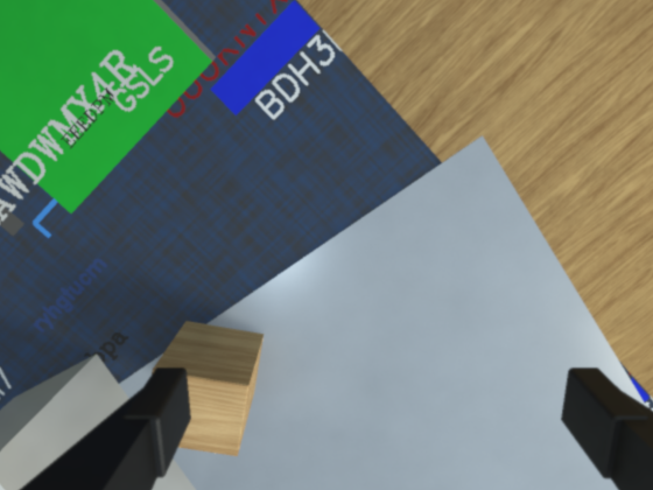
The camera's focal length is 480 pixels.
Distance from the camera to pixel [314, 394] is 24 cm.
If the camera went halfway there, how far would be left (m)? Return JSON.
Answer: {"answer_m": 0.12}
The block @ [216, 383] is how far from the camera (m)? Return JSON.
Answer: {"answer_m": 0.186}
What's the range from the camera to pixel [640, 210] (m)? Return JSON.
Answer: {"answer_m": 0.968}
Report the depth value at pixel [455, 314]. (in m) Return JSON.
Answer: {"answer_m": 0.229}
